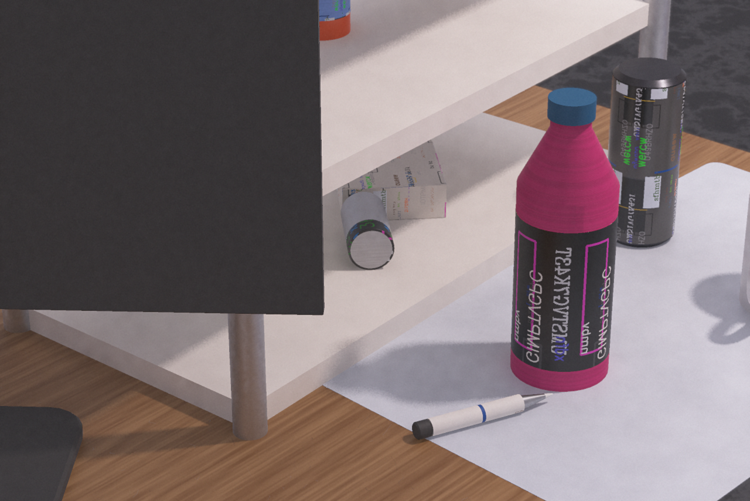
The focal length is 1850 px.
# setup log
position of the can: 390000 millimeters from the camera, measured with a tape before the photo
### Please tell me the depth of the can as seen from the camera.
That 390000 millimeters doesn't fit this picture. I'd estimate 1343 millimeters.

